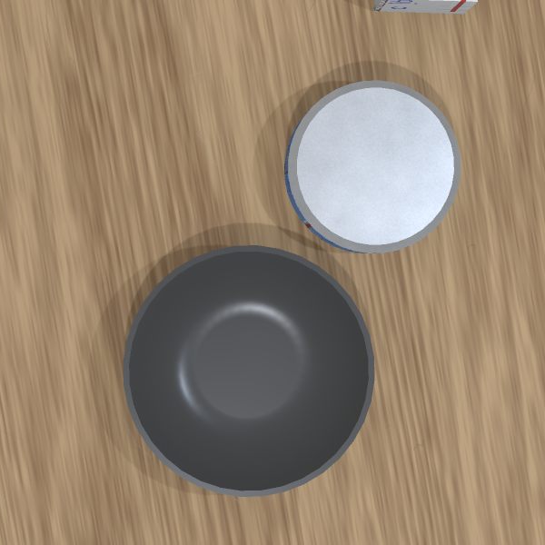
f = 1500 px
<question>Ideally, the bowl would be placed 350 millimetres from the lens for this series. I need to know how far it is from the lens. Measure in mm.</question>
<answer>It's roughly 765 millimetres from the lens.</answer>
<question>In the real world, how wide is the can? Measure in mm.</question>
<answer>About 86 millimetres.</answer>
